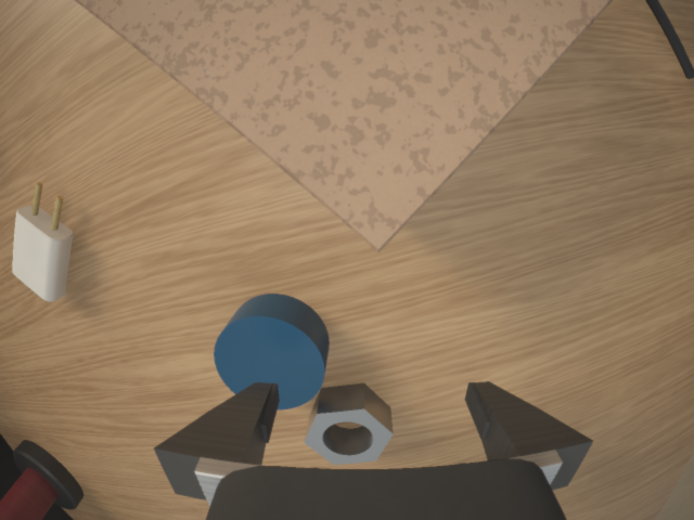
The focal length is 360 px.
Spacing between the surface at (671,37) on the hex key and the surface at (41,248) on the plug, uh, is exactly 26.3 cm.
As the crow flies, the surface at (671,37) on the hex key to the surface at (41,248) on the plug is 26.3 cm.
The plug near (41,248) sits 10.4 cm from the camera.
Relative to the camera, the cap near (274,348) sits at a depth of 10.6 cm.
